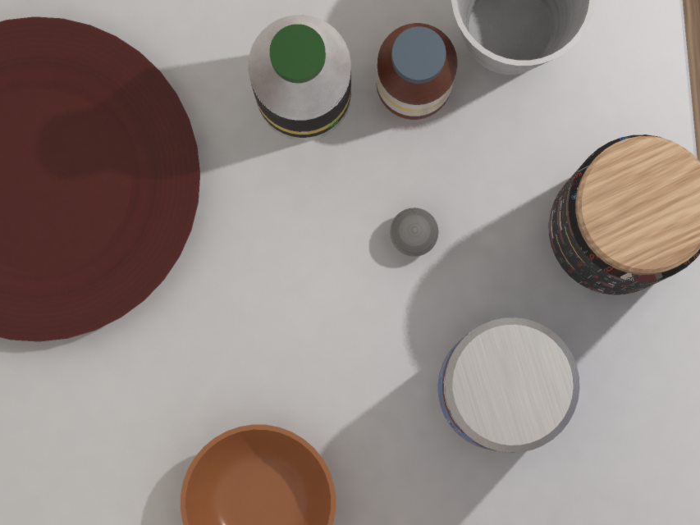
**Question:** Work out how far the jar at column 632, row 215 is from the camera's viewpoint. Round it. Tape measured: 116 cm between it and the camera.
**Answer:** 116 cm

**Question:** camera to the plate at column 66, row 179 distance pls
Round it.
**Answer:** Approx. 130 cm

